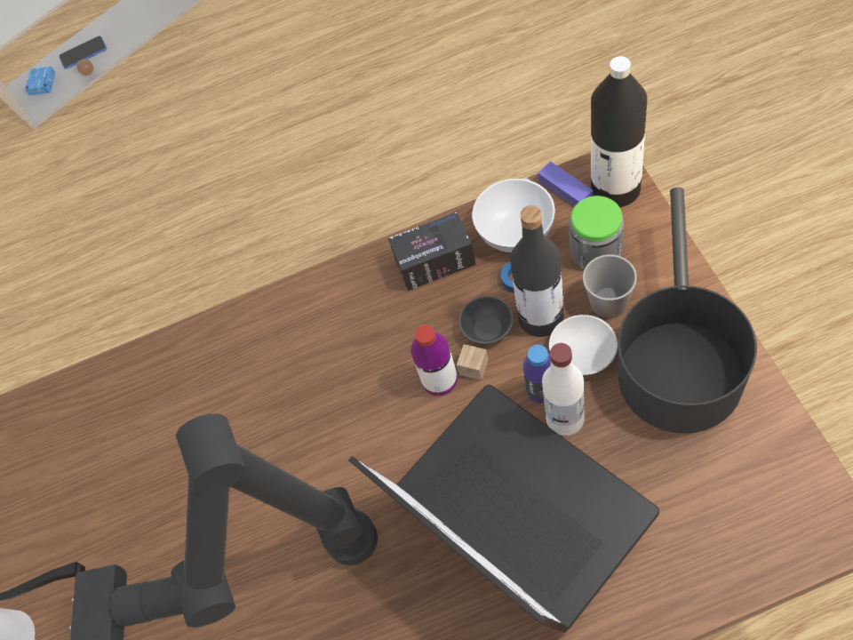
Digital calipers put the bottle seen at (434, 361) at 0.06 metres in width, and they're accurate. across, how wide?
0.06 metres

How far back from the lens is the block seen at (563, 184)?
1.8 metres

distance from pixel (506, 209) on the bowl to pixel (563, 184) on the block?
0.12 metres

